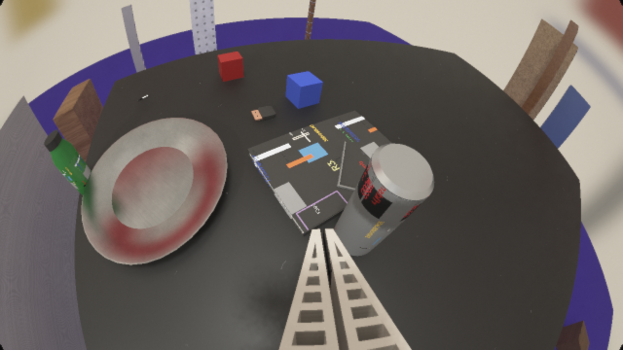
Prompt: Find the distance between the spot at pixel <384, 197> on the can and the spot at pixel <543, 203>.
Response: 60.3 cm

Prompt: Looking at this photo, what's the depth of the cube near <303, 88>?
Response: 35.9 cm

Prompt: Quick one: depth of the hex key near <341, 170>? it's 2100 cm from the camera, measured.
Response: Roughly 29.3 cm. The 2100 cm figure must have the wrong number or unit.

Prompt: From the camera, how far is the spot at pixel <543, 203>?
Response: 34.7 cm

